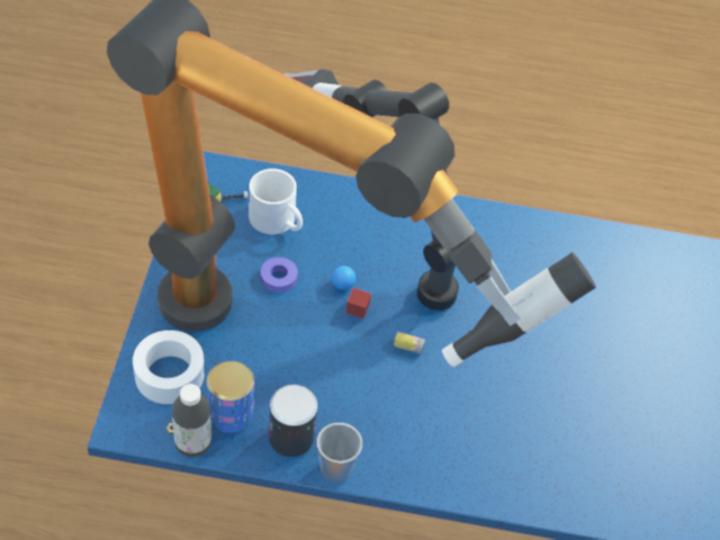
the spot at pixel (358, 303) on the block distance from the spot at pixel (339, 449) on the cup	0.29 m.
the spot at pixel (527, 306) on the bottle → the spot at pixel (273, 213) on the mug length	0.67 m.
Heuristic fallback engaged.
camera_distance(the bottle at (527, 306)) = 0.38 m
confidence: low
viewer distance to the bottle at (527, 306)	1.61 m.
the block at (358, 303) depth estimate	2.06 m.
